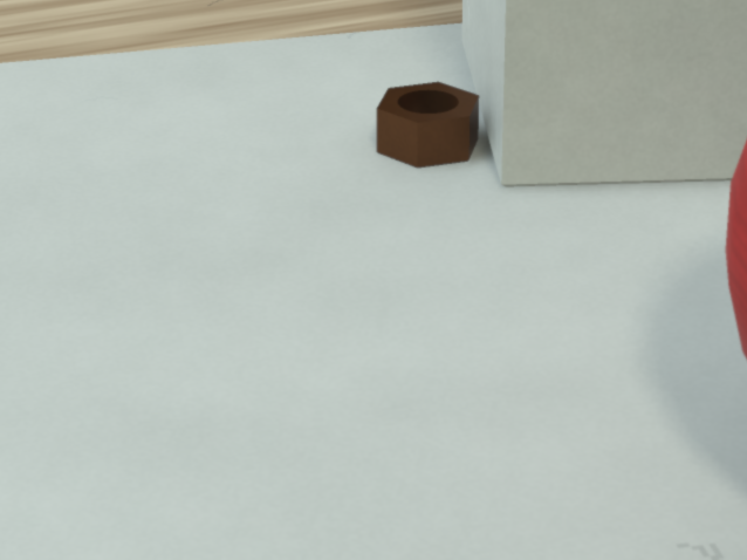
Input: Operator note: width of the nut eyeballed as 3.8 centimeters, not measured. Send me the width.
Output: approximately 1.7 centimeters
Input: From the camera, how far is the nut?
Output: approximately 32.4 centimeters
